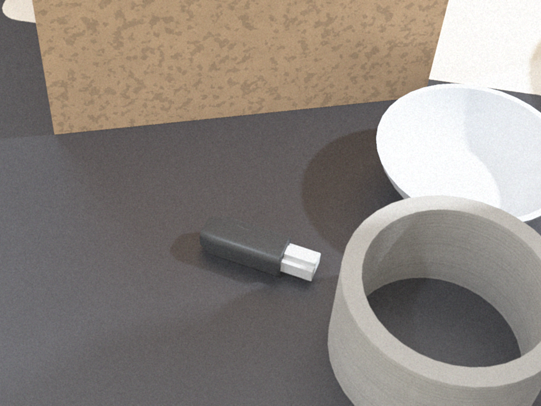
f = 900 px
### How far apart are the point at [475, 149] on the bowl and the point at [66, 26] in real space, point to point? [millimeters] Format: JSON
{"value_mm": 213}

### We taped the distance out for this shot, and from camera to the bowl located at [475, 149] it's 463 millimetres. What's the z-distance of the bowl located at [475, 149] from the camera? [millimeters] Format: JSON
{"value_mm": 463}

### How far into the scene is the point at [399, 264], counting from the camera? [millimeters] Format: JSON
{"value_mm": 400}

